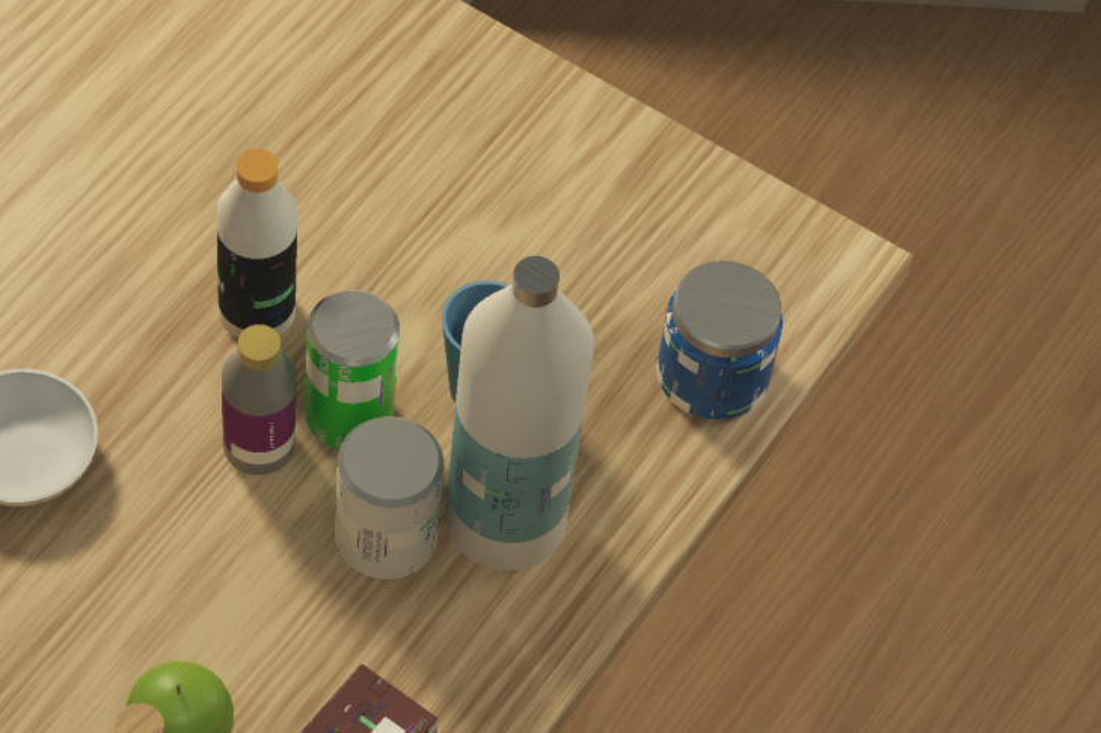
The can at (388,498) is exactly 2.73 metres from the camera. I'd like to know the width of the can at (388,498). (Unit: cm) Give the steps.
Distance ≈ 273.0 cm, as given
Endpoints: (337, 494), (439, 501)
Size in pixels = √((439 − 337)² + (501 − 494)²) = 102 px
Focal length ≈ 3220 px
True size = distance × size in pixels ÷ focal length = 273.0 × 102 ÷ 3220 = 8.6 cm
